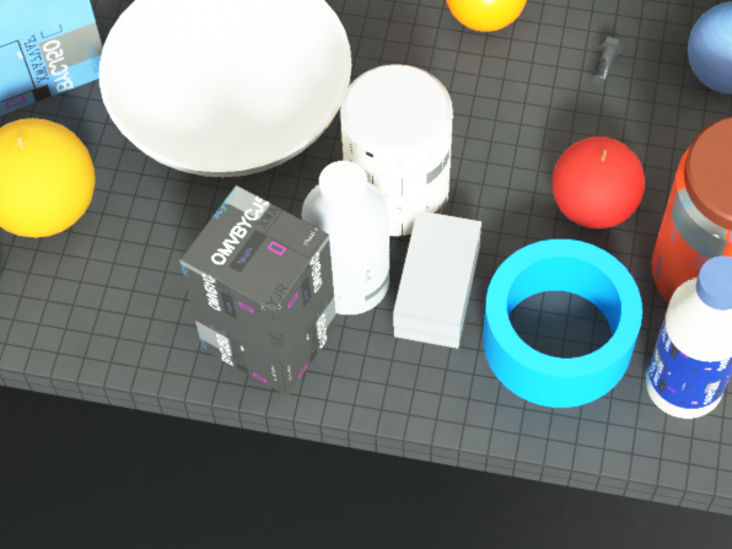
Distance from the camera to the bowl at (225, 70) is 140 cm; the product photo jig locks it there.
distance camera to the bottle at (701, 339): 112.5 cm.
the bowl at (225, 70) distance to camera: 140 cm.
